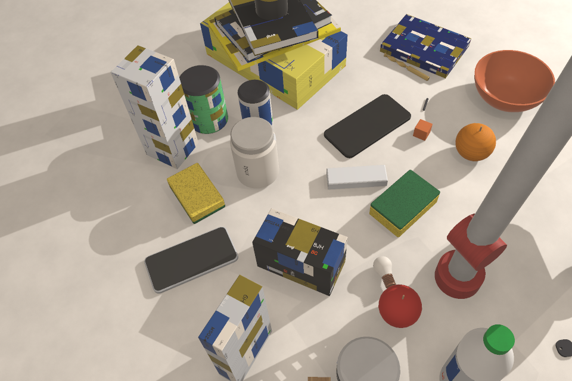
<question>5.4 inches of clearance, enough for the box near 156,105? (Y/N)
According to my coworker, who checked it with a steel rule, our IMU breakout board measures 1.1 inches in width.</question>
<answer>Y.</answer>
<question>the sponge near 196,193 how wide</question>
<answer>2.5 inches, roughly.</answer>
